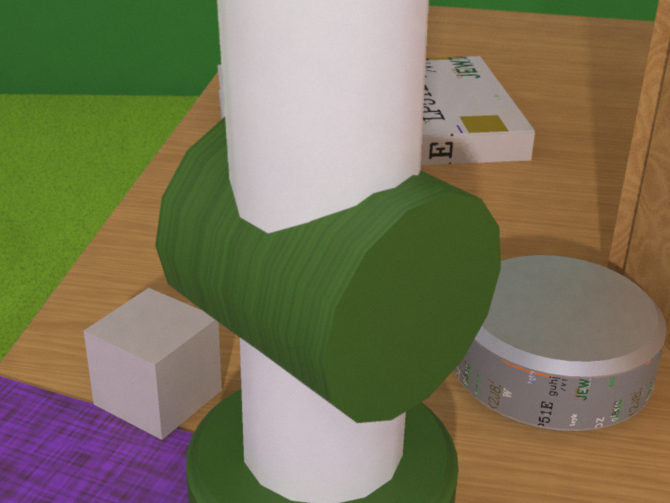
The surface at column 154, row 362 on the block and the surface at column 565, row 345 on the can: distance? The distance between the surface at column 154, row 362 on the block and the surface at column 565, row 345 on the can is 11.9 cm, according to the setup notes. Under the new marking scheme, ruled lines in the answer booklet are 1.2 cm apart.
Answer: 11.9 cm, as you mentioned.
